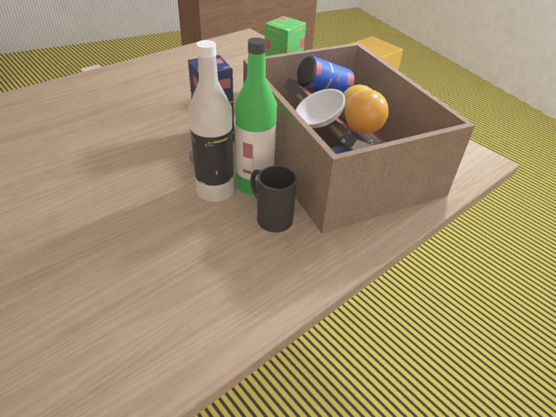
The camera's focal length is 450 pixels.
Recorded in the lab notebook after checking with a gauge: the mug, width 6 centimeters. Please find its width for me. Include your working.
True size ≈ 6.0 cm (from the question)
So the width is 6.0 cm.
